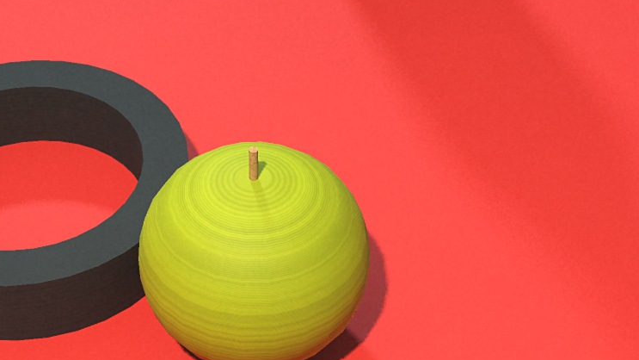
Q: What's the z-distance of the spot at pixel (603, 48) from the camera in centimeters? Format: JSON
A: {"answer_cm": 51}
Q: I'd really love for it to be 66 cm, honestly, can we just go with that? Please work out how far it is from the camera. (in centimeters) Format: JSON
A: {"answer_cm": 51}
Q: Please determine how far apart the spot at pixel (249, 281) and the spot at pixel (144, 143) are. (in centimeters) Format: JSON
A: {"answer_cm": 9}
